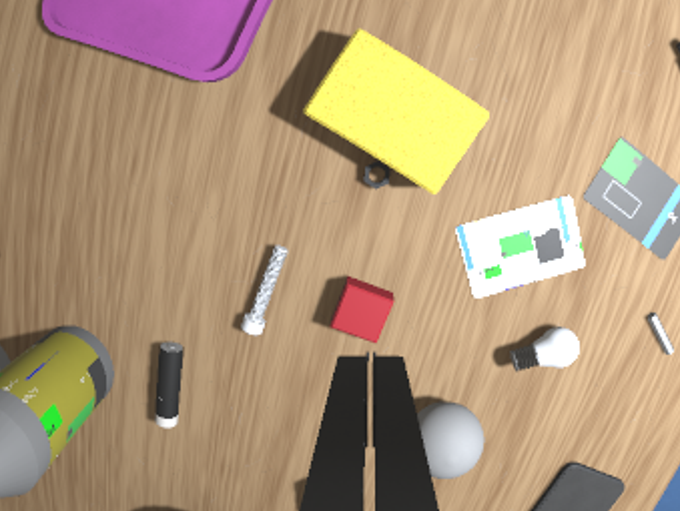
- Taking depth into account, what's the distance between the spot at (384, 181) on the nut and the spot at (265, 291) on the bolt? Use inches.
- 4.2 inches
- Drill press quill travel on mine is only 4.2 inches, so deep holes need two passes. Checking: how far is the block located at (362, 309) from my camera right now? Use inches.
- Roughly 14.2 inches.
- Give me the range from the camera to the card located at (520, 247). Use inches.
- I'd estimate 14.5 inches.
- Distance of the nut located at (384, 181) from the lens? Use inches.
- The depth is 14 inches.
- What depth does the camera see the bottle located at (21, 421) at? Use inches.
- About 10.9 inches from the camera.
